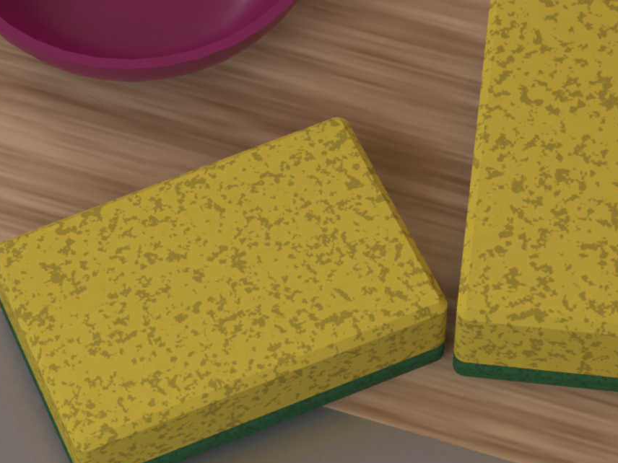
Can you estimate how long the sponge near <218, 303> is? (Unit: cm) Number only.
9.8
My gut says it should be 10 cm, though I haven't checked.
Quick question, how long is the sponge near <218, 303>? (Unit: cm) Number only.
9.8
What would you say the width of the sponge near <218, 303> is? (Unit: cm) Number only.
6.6
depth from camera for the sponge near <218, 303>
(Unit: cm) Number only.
63.6
